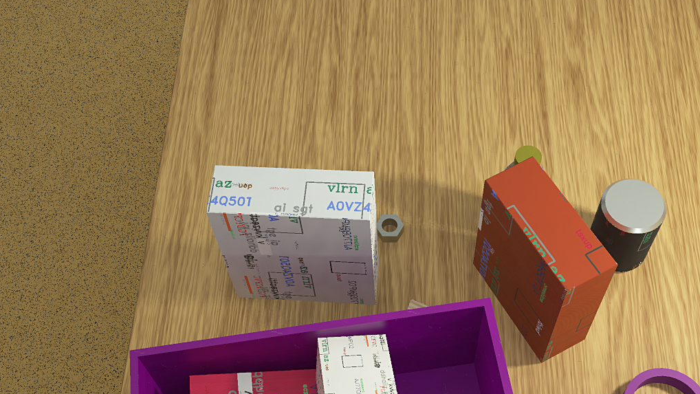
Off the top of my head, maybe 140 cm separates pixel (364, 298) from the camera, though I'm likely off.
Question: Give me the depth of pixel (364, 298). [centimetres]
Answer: It's about 114.2 cm away.

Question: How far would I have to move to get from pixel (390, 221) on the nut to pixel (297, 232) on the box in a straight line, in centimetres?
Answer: It comes to 22.8 cm.

